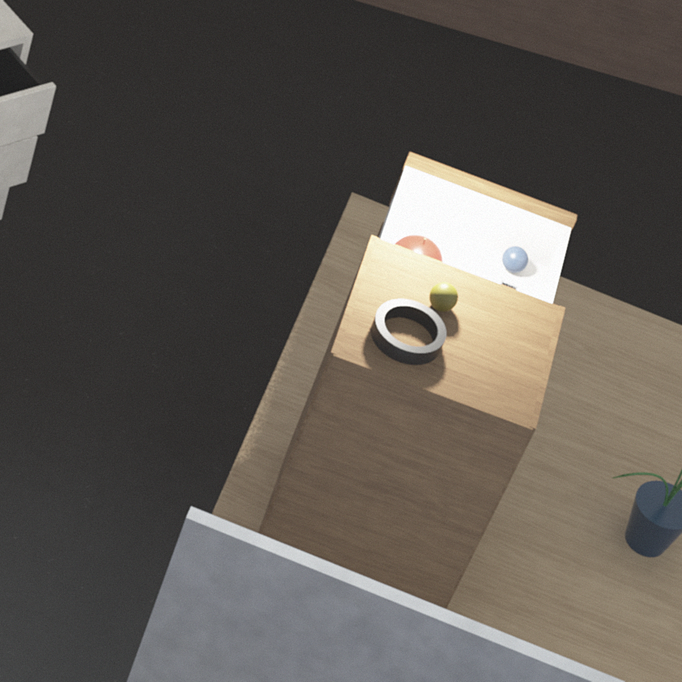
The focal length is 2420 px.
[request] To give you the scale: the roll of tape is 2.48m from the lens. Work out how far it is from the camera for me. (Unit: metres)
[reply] 2.48
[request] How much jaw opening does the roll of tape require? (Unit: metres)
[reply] 0.08
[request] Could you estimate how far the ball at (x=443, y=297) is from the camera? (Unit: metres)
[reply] 2.54
